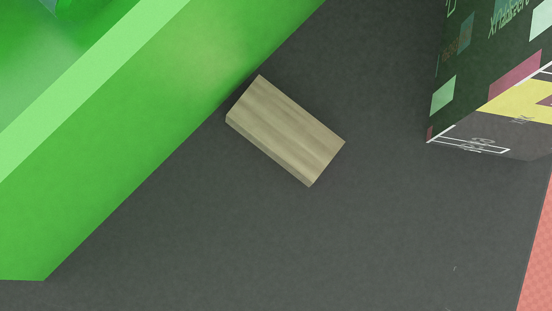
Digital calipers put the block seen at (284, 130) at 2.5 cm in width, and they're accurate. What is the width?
2.5 cm
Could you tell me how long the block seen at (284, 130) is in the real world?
4.7 cm
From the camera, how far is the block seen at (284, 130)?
38.3 cm
